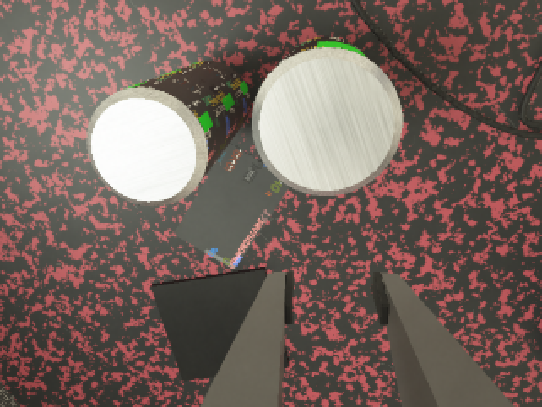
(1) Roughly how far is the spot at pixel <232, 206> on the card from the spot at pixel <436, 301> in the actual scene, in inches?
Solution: 6.8 inches
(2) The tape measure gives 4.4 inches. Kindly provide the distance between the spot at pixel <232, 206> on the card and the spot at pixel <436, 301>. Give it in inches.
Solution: 4.4 inches
